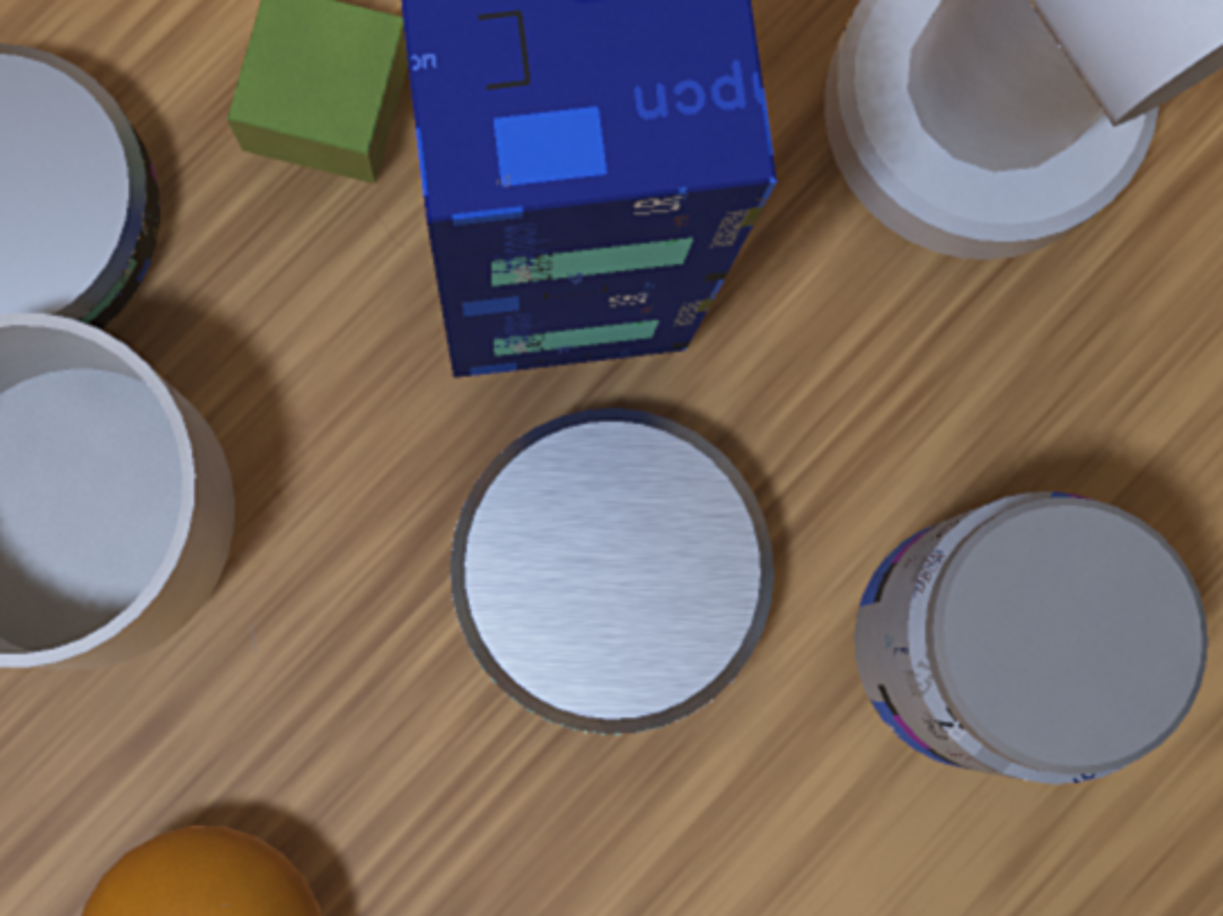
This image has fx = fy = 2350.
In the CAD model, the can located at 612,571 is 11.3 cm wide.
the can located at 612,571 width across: 11.3 cm
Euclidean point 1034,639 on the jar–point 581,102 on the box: 24.8 cm
